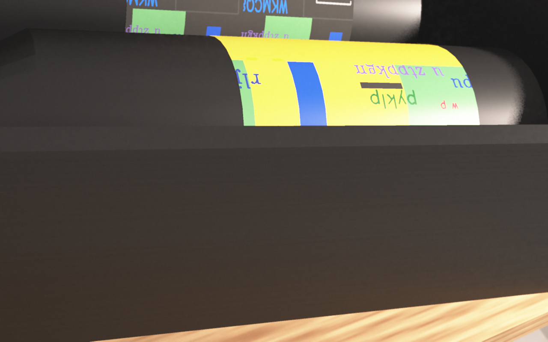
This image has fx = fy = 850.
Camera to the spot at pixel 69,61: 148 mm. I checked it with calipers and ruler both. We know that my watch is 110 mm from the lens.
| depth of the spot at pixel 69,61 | 148 mm |
